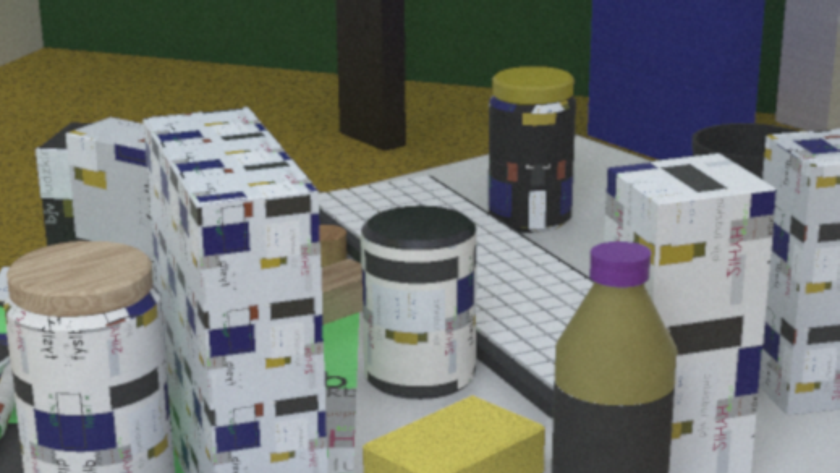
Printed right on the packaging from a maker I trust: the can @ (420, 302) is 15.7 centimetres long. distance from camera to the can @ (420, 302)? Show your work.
Actual span: about 15.7 cm (from the question)
Endpoints: (419, 206), (419, 399)
Span in pixels = 399 - 206 = 193 px
Focal length: about 1670 px
Depth = focal length * actual span / span in pixels = 1670 * 15.7 / 193 = 135.8 cm
